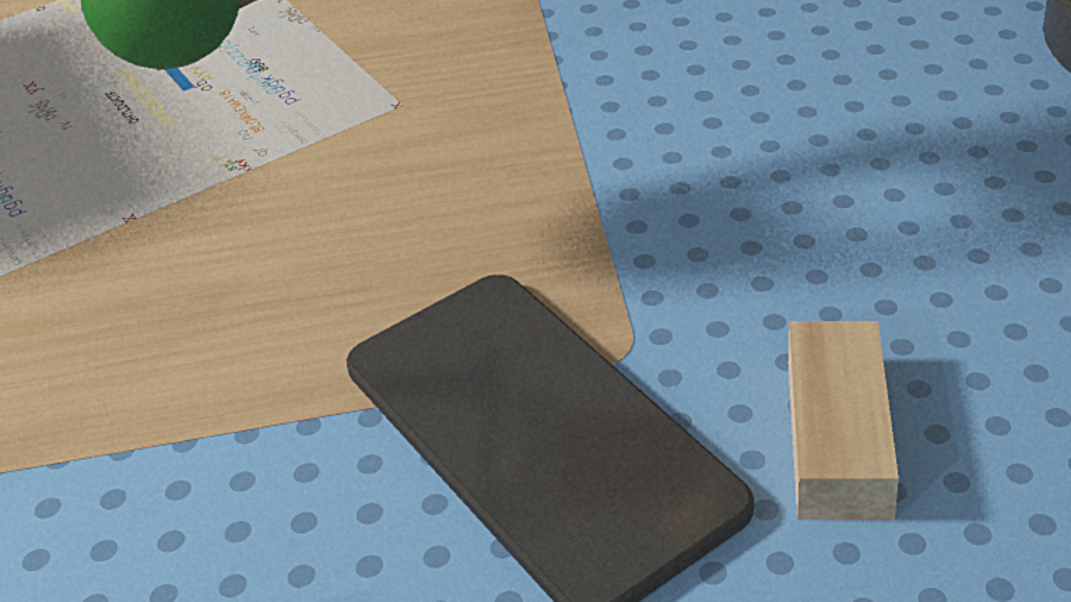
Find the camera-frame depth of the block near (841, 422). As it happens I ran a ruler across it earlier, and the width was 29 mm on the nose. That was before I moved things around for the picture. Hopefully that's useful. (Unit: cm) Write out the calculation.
Real span = 2.9 cm (given)
Edges: (791, 423), (889, 417)
Span in pixels = sqrt((889 - 791)^2 + (423 - 417)^2) = 98 px
Focal length: about 1510 px
Depth = focal length * real span / span in pixels = 1510 * 2.9 / 98 = 44.7 cm
